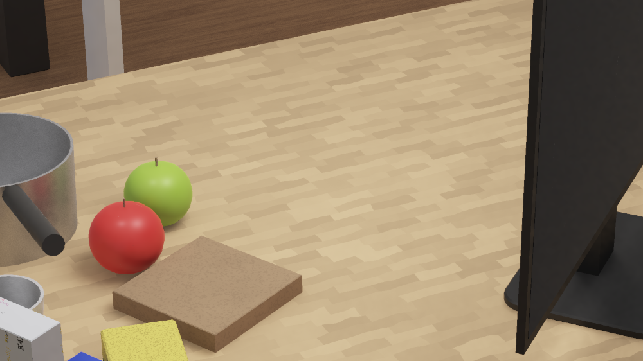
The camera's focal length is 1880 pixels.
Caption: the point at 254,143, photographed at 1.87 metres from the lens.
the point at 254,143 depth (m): 1.87
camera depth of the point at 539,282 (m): 1.41
